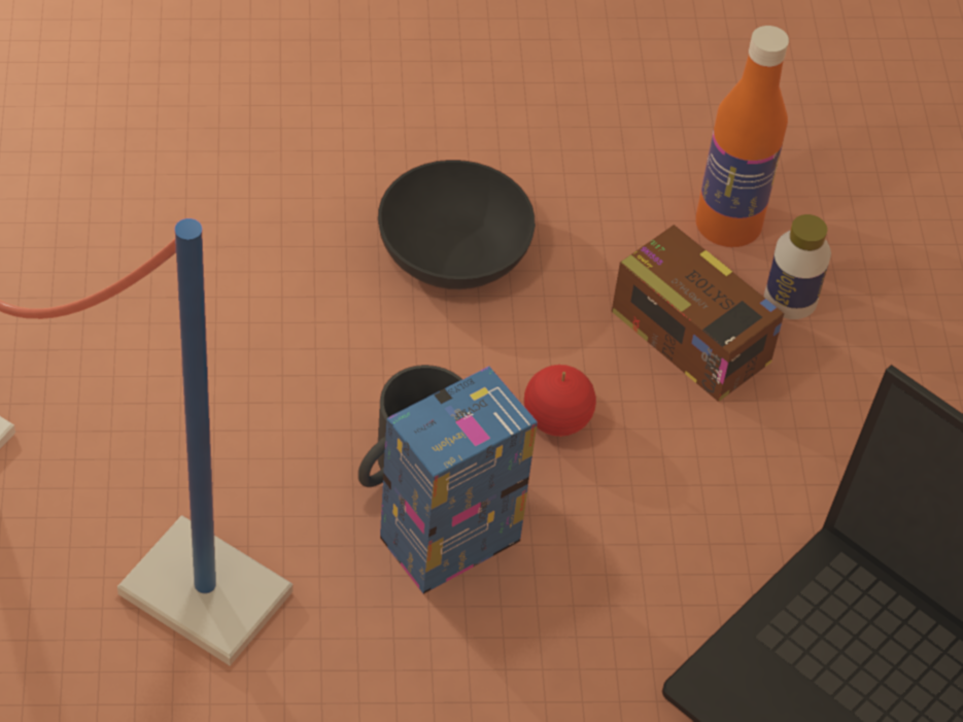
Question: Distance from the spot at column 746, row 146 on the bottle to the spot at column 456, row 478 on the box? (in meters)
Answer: Approx. 0.44 m.

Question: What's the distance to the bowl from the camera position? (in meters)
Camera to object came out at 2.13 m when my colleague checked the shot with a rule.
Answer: 2.13 m.

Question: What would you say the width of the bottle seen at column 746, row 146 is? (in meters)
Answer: Approx. 0.06 m.

